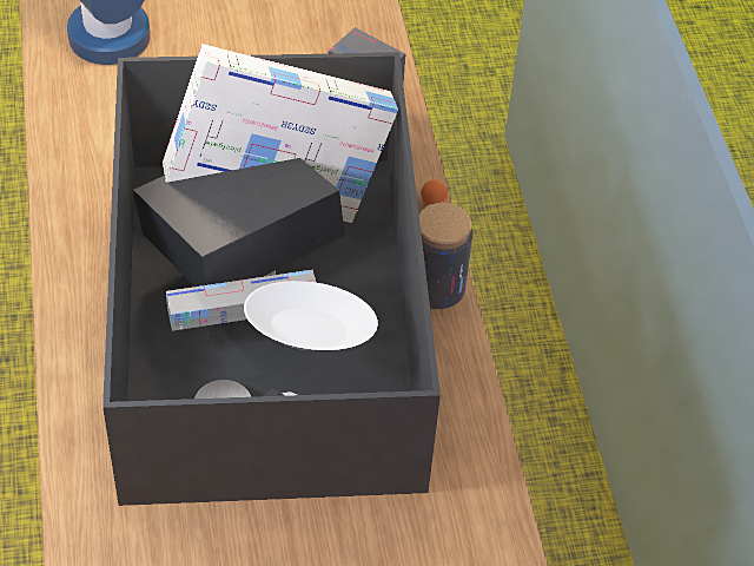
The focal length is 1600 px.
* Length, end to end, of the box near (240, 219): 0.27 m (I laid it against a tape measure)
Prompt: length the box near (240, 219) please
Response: 0.27 m

